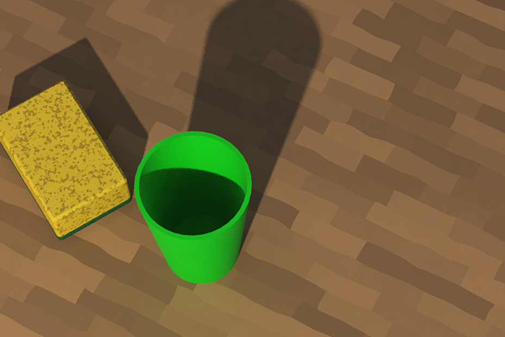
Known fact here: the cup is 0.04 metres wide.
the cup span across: 0.04 metres
